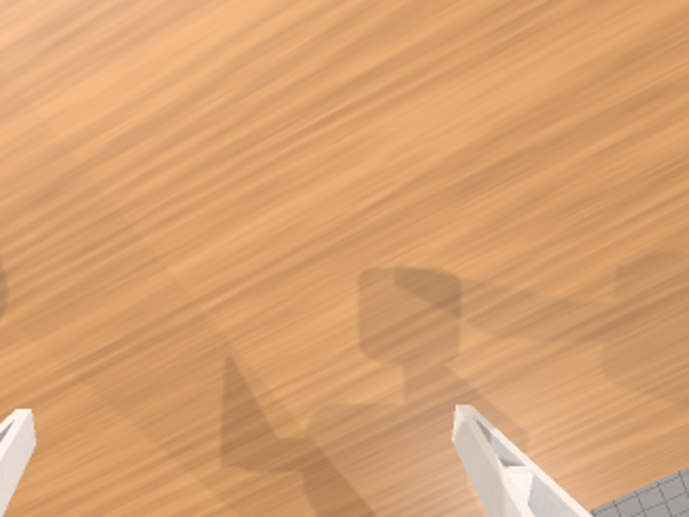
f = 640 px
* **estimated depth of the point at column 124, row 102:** 10.1 inches
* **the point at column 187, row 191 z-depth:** 10.8 inches
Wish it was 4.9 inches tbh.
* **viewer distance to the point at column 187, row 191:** 10.8 inches
